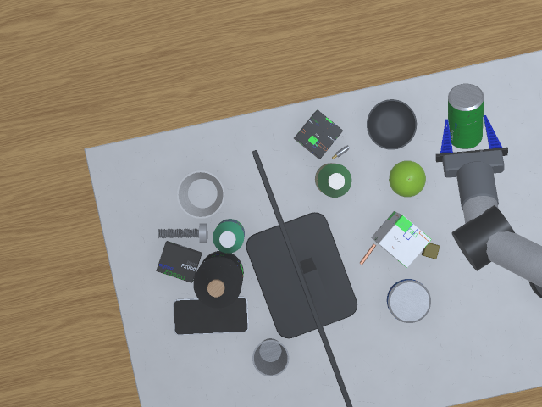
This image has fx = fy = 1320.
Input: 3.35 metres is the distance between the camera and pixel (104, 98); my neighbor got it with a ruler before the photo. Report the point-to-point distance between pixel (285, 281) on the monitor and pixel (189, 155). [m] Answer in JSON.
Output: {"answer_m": 0.31}
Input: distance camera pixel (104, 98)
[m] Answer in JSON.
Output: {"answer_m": 3.35}
